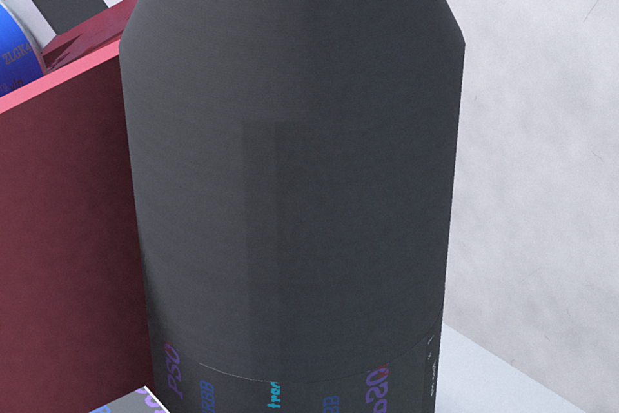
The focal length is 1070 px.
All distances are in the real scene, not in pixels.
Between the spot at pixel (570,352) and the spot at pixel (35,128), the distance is 65.3 cm.
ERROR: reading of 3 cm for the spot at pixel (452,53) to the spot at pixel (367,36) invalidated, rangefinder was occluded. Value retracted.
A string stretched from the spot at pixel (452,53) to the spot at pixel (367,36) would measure 2.9 cm.
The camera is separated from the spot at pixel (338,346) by 27.4 cm.
